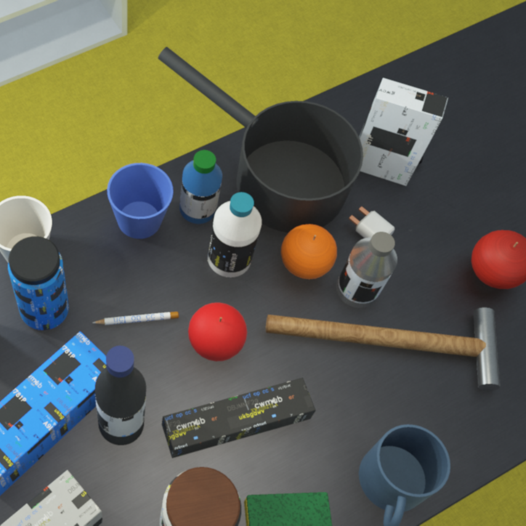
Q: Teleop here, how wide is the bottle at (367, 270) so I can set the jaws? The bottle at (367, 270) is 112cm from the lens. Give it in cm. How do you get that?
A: Depth ≈ 112.0 cm (given)
Opposite edges: (348, 257), (387, 280)
Span in the image = √((387 - 348)² + (280 - 257)²) = 45 px
Focal length ≈ 850 px
Real span = depth × span in the image / focal length = 112.0 × 45 / 850 = 5.9 cm
